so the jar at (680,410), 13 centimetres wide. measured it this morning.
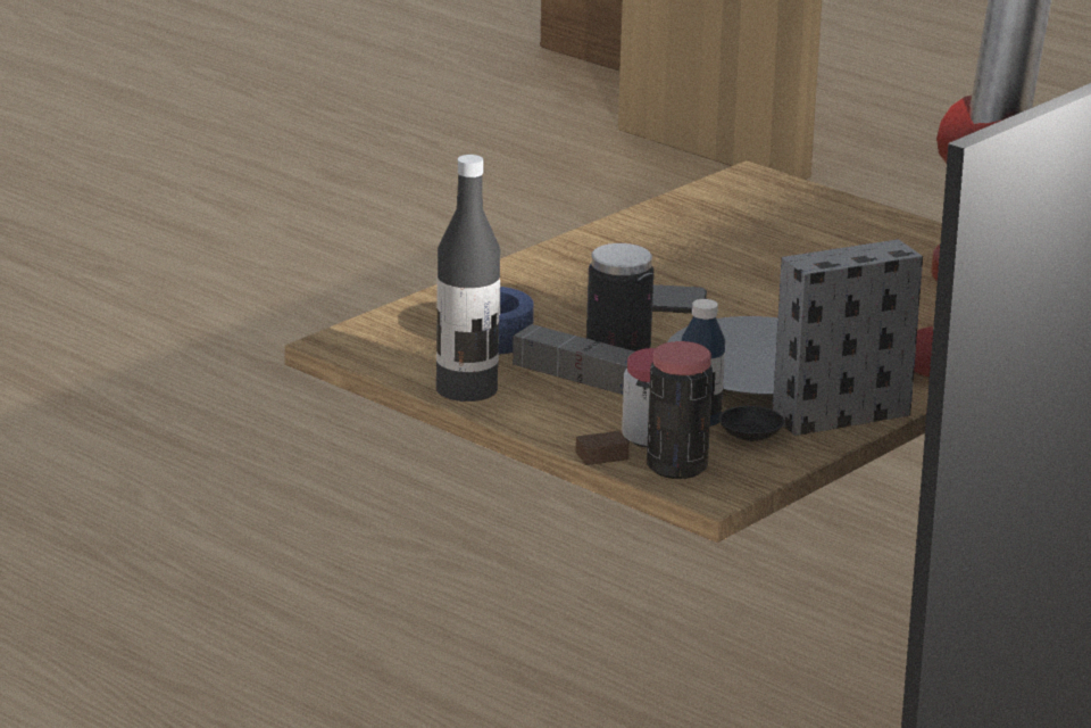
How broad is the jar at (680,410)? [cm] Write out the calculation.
Physical size = 13.0 cm (your figure)
There's nothing to calculate: the width is 13.0 cm.
